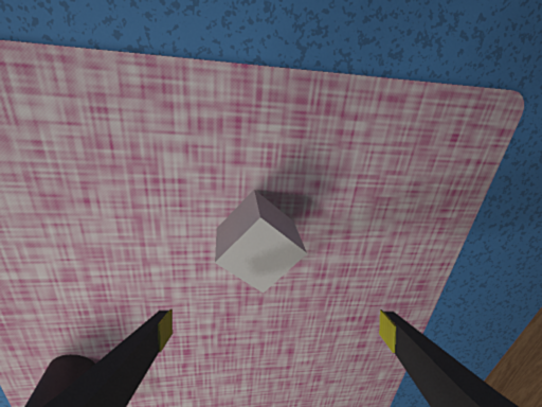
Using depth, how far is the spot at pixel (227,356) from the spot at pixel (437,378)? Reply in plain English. 24 cm
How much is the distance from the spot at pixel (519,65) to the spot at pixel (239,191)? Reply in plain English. About 21.6 cm.
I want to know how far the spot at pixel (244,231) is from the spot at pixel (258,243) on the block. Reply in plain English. Close to 1.2 cm.
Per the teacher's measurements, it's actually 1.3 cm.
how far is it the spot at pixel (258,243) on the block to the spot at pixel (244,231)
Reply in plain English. 1.3 cm, as you mentioned.
